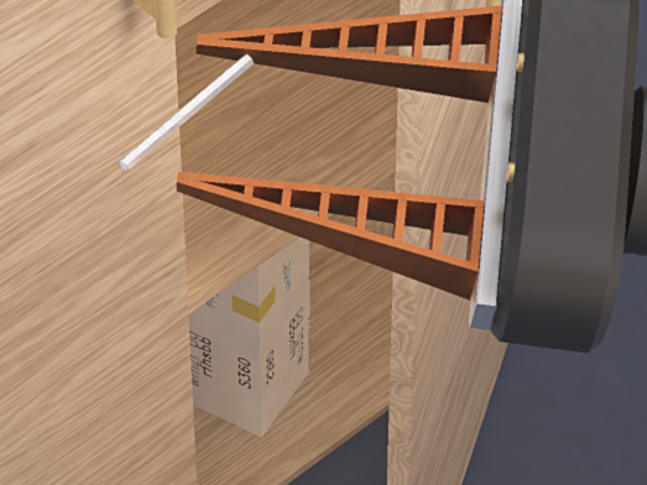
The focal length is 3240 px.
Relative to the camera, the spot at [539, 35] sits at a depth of 86cm.
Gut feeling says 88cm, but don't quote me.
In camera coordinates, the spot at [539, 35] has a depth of 86cm.
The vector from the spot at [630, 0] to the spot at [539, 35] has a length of 3cm.
